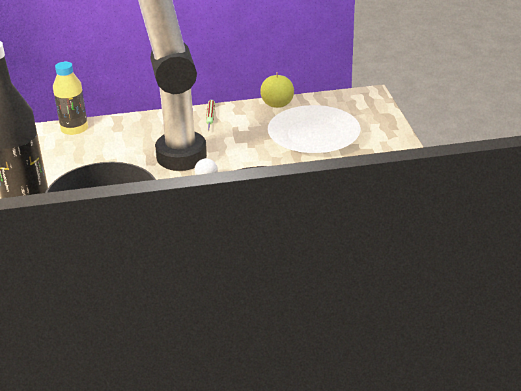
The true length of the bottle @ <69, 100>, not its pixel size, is 0.14 m.
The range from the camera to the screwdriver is 1.66 m.
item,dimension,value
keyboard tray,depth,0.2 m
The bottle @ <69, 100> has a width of 0.05 m.
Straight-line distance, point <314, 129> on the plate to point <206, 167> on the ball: 0.25 m.
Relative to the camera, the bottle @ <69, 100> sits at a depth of 1.59 m.
